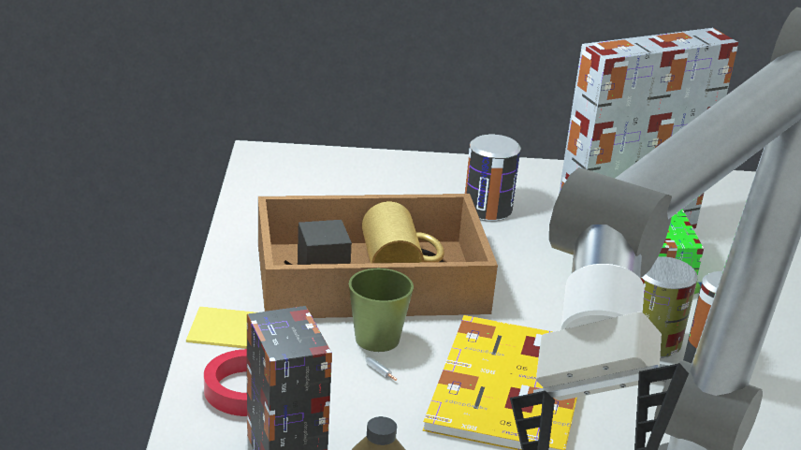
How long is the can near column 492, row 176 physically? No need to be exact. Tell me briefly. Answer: Probably 13 cm.
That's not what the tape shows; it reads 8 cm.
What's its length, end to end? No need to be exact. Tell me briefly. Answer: It's 8 cm, as stated.
